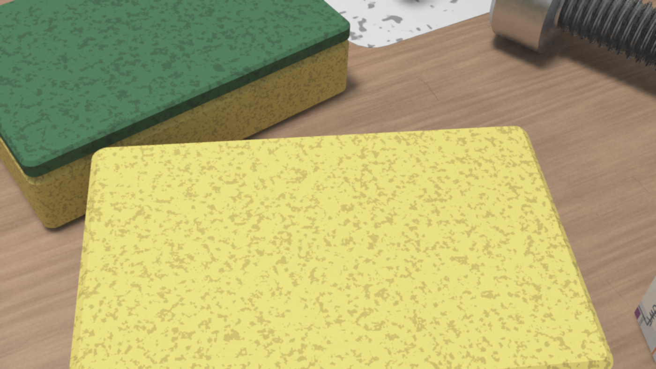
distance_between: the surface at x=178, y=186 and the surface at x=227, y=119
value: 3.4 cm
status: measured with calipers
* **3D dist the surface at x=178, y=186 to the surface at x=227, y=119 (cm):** 3.4
